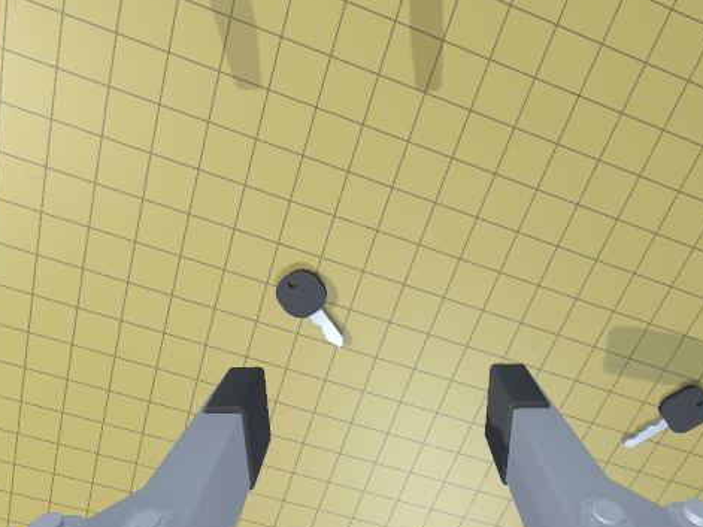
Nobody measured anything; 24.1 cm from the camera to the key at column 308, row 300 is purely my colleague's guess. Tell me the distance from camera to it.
21.4 cm
